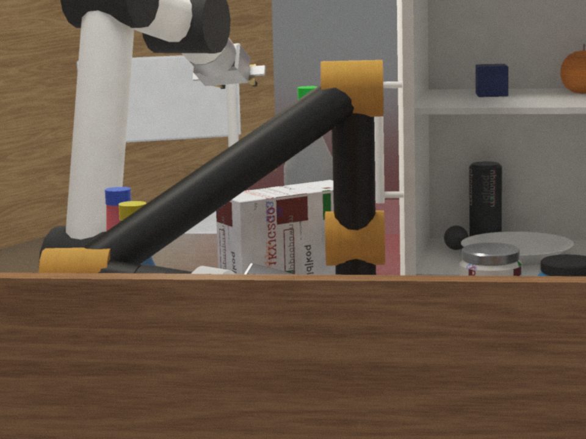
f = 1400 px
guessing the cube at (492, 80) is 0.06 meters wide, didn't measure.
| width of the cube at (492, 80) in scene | 0.05 meters |
